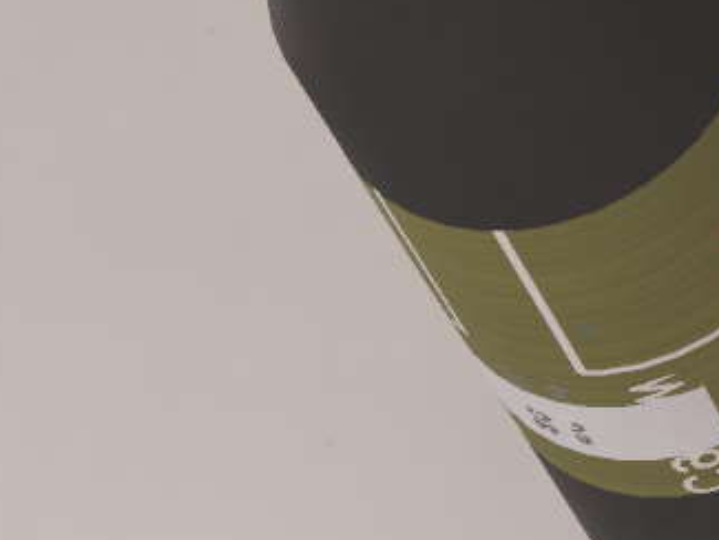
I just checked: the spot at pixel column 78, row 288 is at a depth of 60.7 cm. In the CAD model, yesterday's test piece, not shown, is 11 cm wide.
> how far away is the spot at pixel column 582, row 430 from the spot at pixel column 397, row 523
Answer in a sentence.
Measured point to point, the spot at pixel column 397, row 523 and the spot at pixel column 582, row 430 are 6.8 cm apart.
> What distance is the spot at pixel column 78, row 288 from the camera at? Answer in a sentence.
Measured from the camera, the spot at pixel column 78, row 288 is 60.7 cm away.
